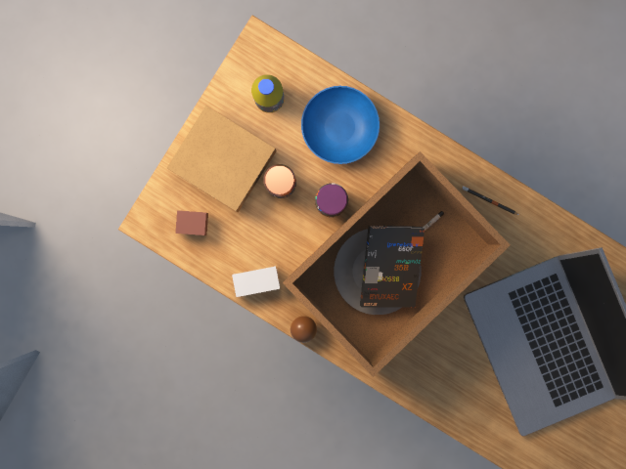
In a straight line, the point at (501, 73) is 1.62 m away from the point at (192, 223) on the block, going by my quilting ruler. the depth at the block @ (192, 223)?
2.96 m
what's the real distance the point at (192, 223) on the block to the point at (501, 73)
1.62 m
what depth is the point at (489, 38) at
4.14 m
